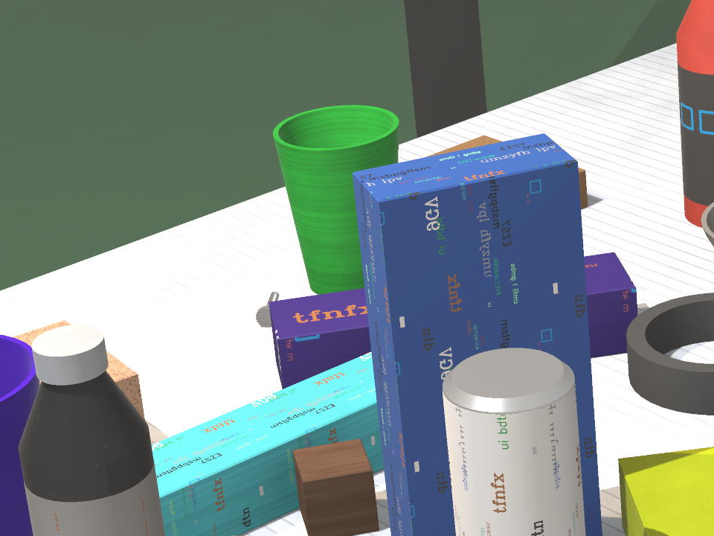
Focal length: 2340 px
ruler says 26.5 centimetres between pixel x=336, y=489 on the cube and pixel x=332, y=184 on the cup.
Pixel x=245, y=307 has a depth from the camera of 133.6 centimetres.
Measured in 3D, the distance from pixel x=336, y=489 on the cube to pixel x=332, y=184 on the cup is 26.5 centimetres.
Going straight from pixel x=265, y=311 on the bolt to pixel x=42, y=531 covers 35.1 centimetres.
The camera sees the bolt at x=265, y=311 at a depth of 130.4 centimetres.
